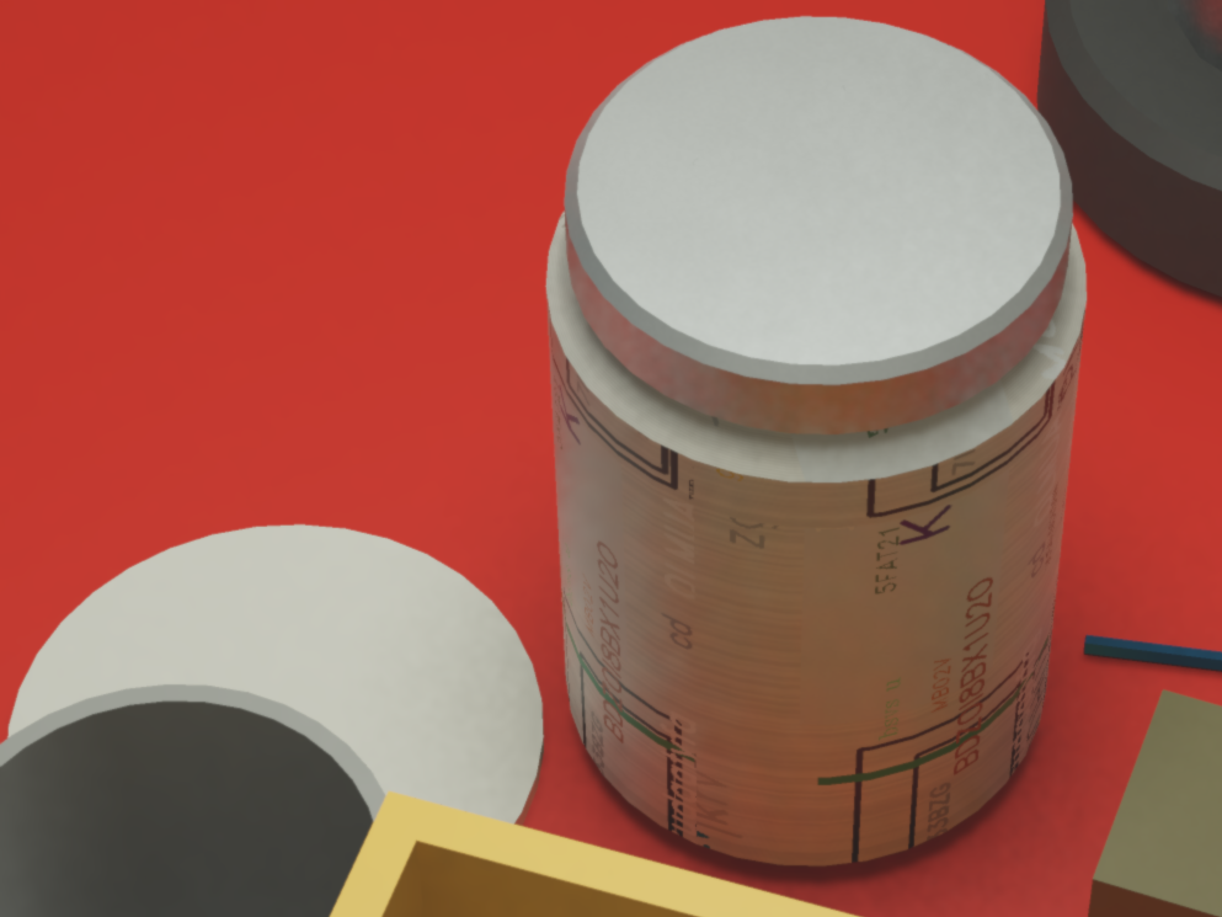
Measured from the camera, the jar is 0.585 metres away.
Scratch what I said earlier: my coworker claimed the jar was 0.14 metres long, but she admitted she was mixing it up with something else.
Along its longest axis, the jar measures 0.141 metres.
